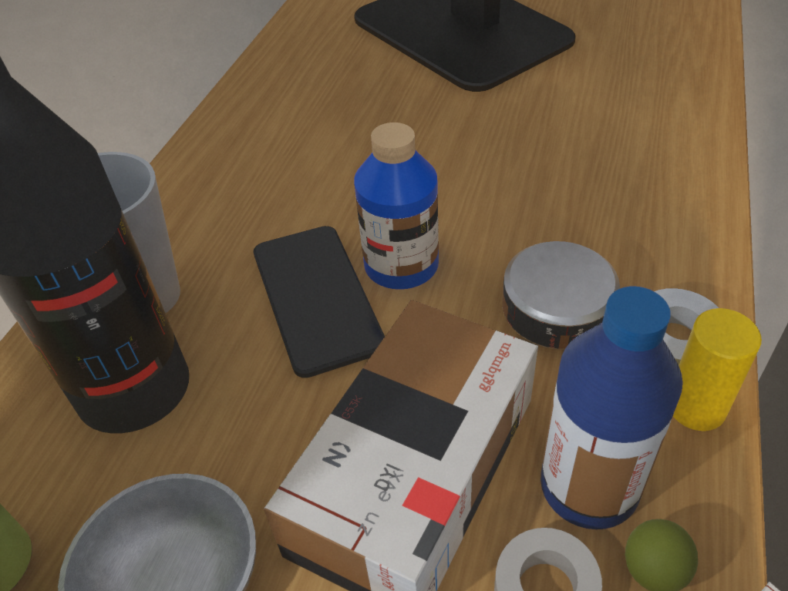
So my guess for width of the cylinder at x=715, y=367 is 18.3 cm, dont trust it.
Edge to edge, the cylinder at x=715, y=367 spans 3.9 cm.
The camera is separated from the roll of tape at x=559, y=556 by 42.8 cm.
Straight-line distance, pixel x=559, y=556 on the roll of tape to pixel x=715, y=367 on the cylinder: 14.5 cm.
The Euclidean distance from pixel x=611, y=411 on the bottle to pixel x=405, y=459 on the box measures 11.9 cm.
